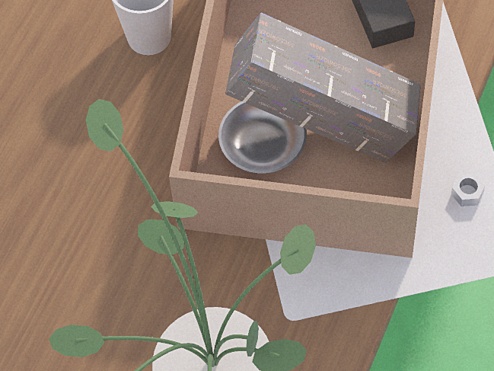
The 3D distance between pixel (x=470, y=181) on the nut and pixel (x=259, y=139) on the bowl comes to 0.24 meters.
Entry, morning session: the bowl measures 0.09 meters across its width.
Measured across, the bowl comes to 0.09 meters.
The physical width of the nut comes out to 0.03 meters.
